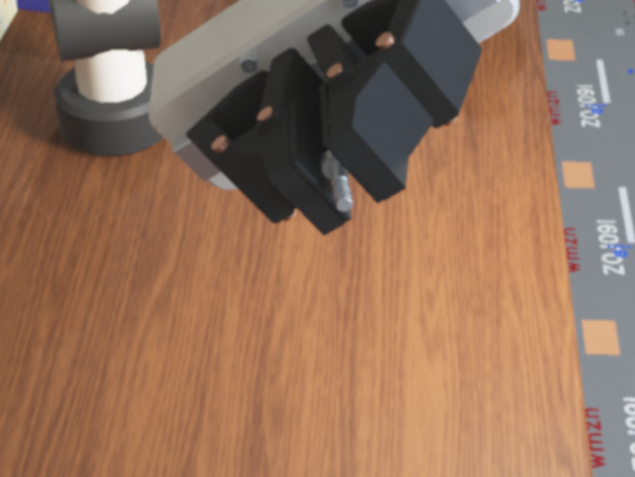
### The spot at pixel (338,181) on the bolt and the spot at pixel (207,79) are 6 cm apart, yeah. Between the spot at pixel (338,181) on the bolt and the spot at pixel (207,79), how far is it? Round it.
6 cm

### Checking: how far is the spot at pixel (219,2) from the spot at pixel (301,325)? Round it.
35 cm

